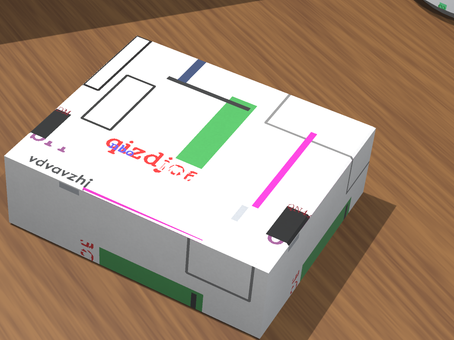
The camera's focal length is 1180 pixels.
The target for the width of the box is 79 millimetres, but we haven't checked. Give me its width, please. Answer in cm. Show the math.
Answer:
Distance from the camera ≈ 38.4 cm
Edge pixels: (54, 110), (329, 239)
Apparent size = √((329 − 54)² + (239 − 110)²) = 304 px
Actual size = distance from the camera × apparent size / focal length = 38.4 × 304 / 1180 = 9.9 cm
